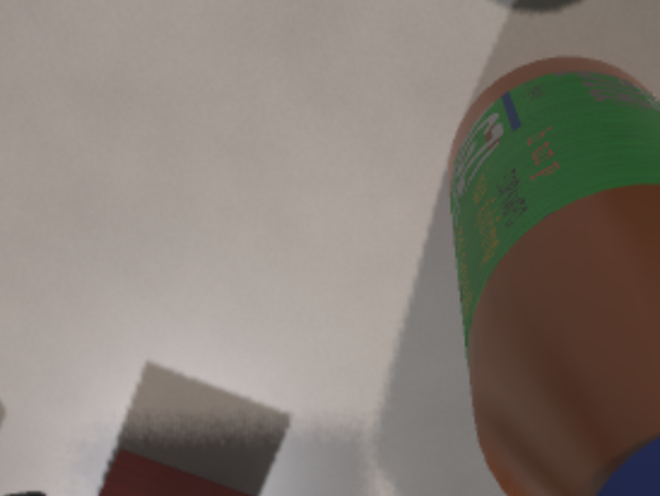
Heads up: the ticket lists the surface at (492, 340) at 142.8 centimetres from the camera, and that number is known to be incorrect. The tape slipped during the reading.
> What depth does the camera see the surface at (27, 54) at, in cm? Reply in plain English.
The camera sees the surface at (27, 54) at a depth of 24.2 centimetres.
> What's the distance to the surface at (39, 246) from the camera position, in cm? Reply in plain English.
Measured from the camera, the surface at (39, 246) is 25.5 centimetres away.
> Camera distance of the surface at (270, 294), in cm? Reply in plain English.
Along the camera's viewing axis, the surface at (270, 294) is 25.6 centimetres out.
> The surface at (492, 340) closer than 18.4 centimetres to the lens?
yes
